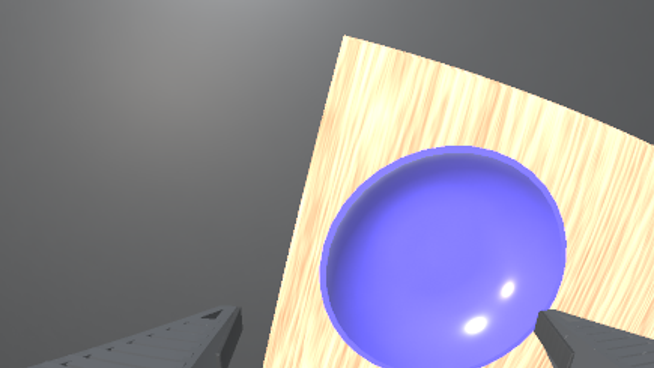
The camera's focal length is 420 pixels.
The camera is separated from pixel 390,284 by 0.22 m.
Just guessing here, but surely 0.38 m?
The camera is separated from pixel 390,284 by 0.22 m.
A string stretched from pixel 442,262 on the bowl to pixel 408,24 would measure 0.71 m.
